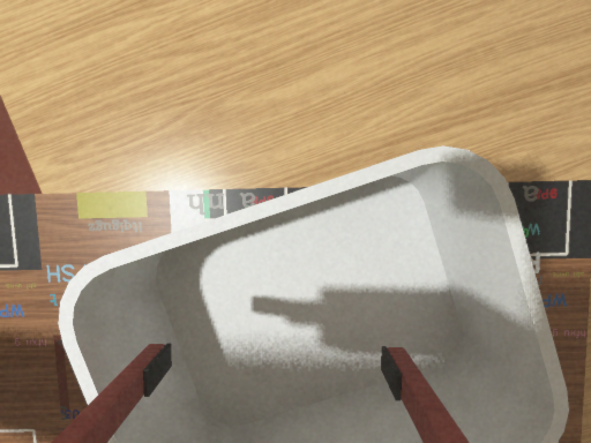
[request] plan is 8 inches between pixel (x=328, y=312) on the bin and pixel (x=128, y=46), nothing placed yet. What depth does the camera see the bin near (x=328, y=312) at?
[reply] It's about 8.7 inches away.
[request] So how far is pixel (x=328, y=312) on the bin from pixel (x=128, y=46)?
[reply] Somewhere around 9.7 inches.
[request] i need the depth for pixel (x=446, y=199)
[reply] Close to 7 inches.
